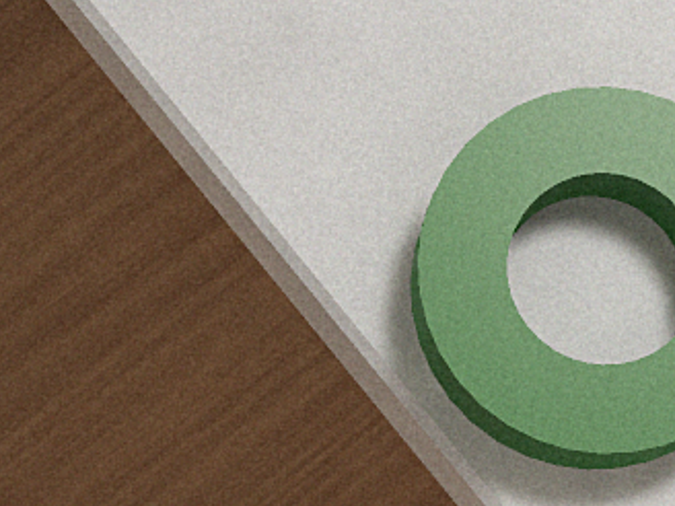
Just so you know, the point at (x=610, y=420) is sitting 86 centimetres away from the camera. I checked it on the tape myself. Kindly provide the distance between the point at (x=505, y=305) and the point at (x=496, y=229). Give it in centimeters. 1.7 centimeters
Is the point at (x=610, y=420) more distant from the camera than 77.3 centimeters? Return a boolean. True
